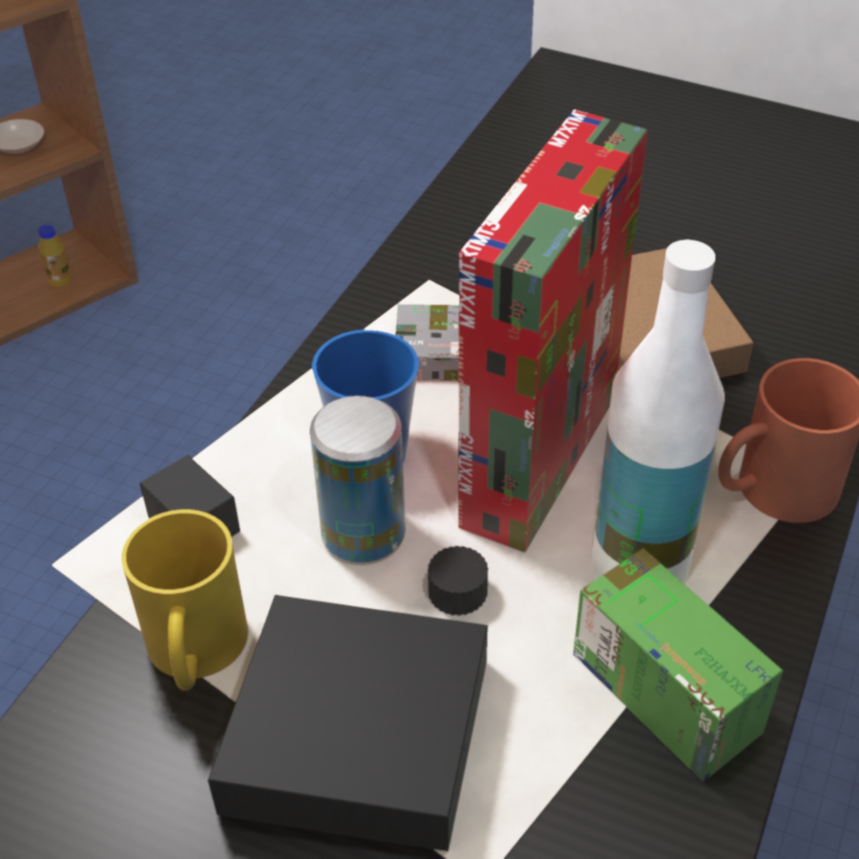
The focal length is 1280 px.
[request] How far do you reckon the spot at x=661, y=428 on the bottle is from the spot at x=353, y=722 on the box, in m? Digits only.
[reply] 0.279
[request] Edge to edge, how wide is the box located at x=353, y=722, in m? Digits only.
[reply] 0.157
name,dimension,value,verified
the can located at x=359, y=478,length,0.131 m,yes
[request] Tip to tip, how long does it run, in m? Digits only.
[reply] 0.131
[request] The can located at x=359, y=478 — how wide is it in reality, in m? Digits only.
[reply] 0.064
